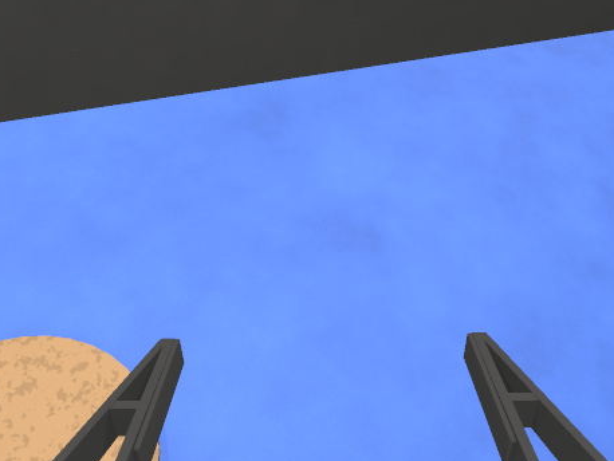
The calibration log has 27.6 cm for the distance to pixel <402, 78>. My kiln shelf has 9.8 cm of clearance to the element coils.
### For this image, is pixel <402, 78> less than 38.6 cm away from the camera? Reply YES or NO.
YES

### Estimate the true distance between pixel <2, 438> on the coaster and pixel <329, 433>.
10 cm

